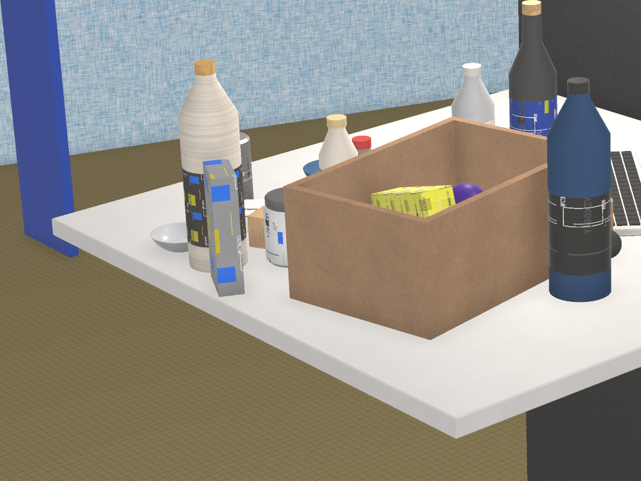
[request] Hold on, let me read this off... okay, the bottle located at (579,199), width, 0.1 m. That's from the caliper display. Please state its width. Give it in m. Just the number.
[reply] 0.1
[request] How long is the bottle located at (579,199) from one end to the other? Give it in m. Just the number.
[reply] 0.37
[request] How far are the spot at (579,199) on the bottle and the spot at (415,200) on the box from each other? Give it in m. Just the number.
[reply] 0.26
